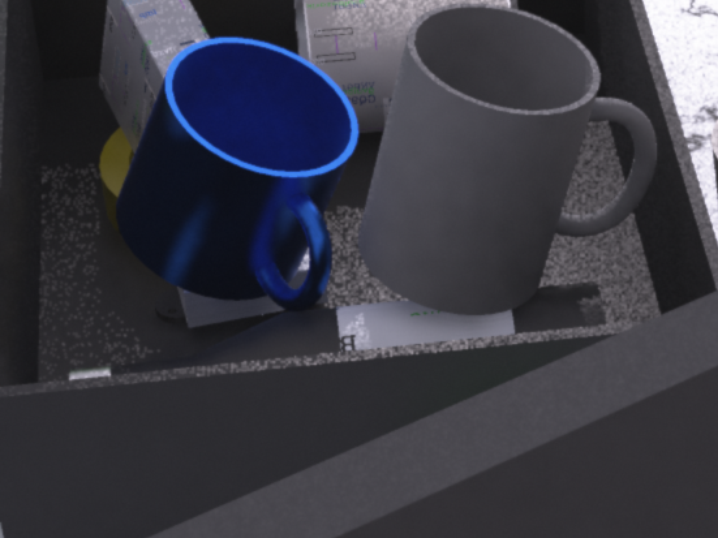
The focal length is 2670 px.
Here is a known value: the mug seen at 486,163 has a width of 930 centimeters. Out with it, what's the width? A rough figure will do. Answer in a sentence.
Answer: 930 centimeters can't be right. It looks like about 12 centimeters.
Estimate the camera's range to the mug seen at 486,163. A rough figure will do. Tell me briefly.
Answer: Estimated at 110 centimeters.
